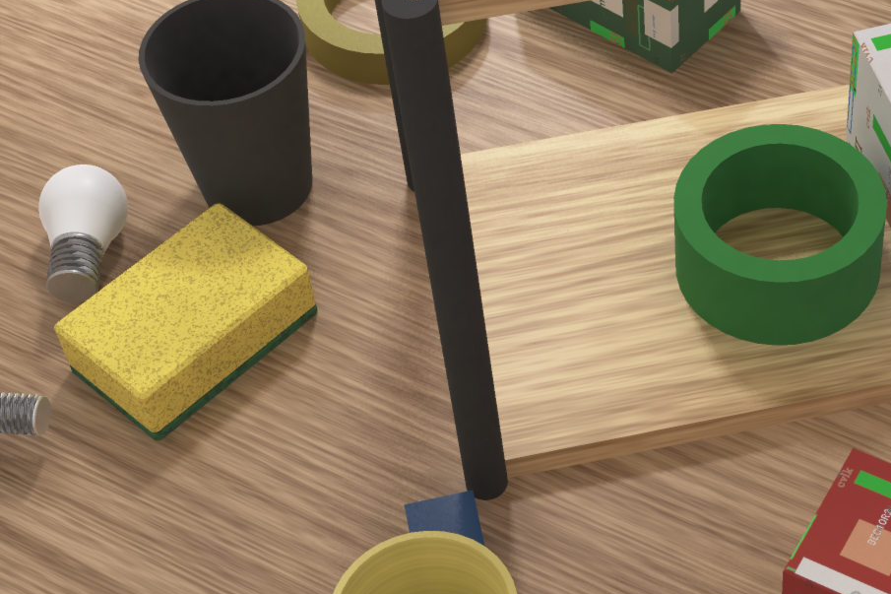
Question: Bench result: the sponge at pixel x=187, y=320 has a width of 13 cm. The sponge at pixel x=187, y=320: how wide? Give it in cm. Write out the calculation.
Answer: Physical size = 13.0 cm (given)
So the width is 13.0 cm.
